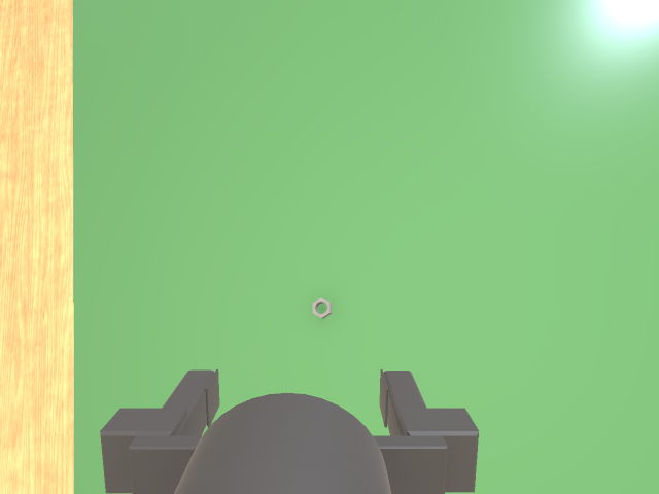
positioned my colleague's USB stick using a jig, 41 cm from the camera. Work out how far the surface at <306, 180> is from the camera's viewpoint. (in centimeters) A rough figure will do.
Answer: 25 cm
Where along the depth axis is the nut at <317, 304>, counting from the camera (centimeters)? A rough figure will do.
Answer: 23 cm
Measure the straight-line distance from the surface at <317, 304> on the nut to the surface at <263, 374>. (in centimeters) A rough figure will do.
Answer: 5 cm
